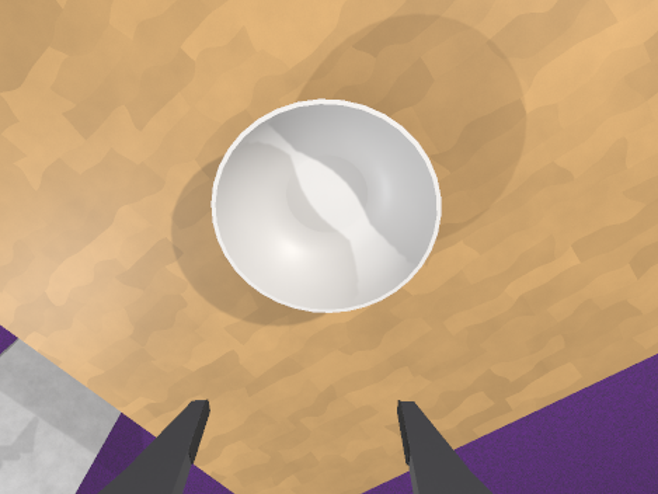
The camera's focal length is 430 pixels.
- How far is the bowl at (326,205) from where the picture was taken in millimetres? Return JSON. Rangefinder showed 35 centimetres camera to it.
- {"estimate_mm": 350}
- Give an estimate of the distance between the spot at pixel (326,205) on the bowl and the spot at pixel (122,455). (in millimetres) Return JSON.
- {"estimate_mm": 2048}
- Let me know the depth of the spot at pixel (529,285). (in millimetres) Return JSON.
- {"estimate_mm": 385}
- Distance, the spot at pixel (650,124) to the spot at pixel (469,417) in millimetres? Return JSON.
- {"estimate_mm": 320}
